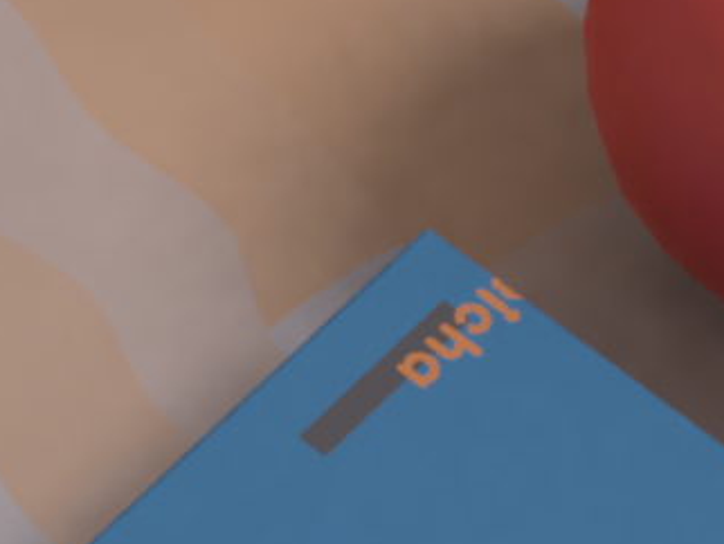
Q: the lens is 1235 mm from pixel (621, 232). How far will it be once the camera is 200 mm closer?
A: That would be 1035 mm.
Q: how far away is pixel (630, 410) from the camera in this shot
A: The depth is 1173 mm.
